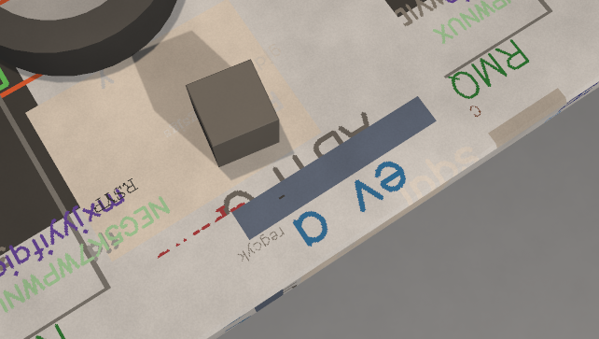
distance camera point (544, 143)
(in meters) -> ~1.24 metres
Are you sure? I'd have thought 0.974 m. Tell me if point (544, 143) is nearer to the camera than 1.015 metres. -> no
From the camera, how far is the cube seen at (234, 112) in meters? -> ~0.272 metres
